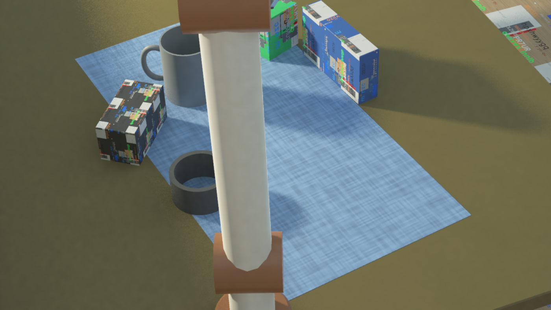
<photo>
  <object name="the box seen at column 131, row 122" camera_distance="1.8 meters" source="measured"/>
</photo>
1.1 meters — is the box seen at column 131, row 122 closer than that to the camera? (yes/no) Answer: no
